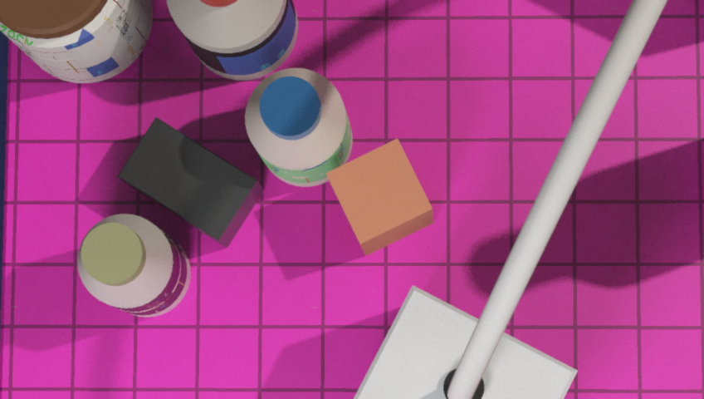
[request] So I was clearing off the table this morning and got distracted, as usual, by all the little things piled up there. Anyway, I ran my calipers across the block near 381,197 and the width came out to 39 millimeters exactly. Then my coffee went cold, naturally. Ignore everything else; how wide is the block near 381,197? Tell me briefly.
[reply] The block near 381,197 measures 39 millimeters across.
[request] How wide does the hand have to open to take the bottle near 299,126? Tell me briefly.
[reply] Width-wise, the bottle near 299,126 comes in at 47 millimeters.
